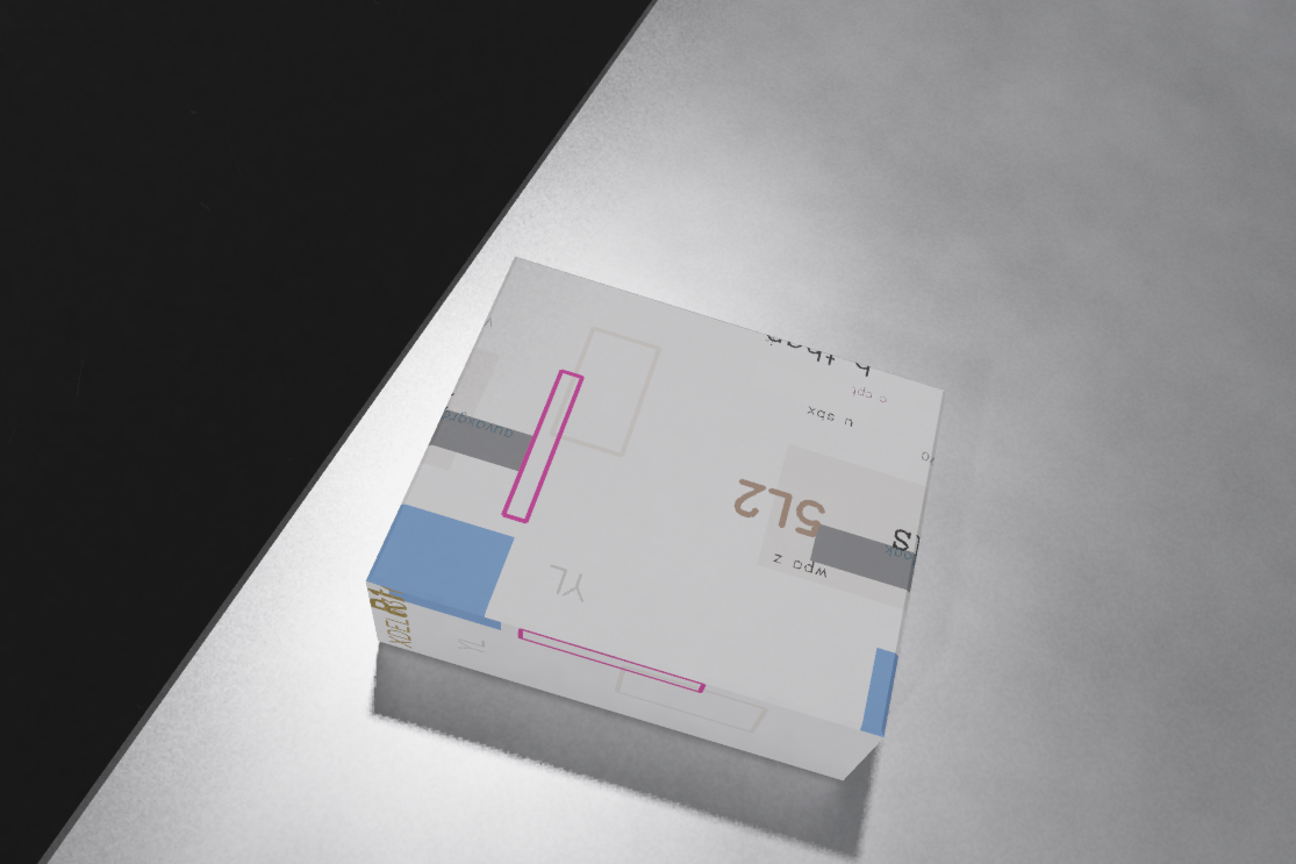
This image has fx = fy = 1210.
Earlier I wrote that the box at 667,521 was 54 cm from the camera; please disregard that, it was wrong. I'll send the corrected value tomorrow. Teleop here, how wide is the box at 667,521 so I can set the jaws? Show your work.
Distance from the camera: about 19.7 cm
Edge pixels: (429, 443), (910, 588)
Size in pixels = sqrt((910 - 429)^2 + (588 - 443)^2) = 502 px
Real size = distance from the camera * size in pixels / focal length = 19.7 * 502 / 1210 = 8.2 cm
